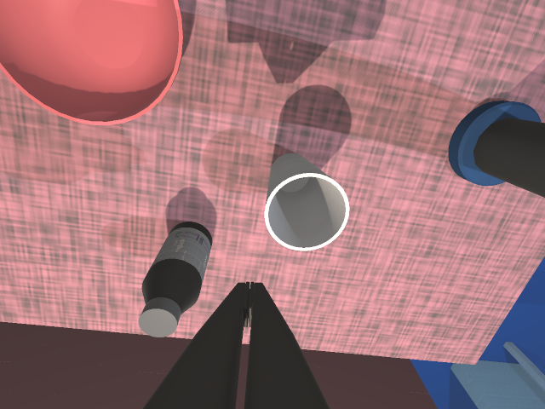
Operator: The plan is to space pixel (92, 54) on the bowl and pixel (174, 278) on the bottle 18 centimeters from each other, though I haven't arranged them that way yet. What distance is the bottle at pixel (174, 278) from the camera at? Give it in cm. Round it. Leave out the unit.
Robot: 25
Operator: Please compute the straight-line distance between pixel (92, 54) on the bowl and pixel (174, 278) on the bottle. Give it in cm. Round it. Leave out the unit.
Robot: 22
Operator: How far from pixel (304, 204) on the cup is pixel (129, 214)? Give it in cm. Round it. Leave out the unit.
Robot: 20
